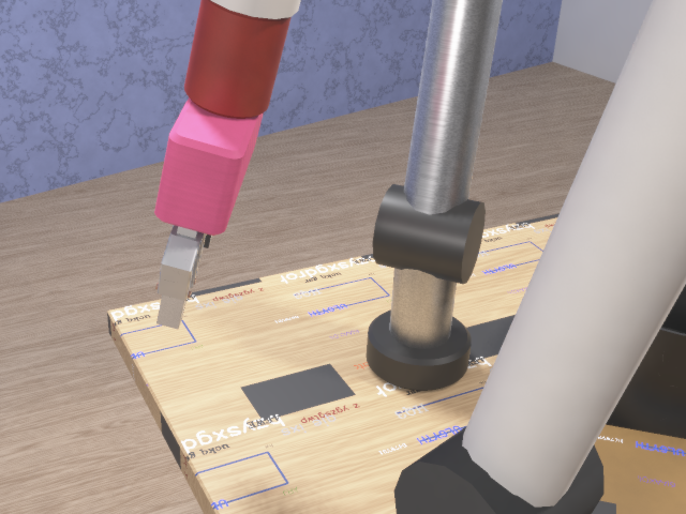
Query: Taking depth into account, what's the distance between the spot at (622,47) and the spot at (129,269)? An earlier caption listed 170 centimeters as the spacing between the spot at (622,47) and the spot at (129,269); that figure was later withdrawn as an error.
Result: 244.4 centimeters
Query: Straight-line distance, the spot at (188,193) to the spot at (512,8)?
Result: 362.3 centimeters
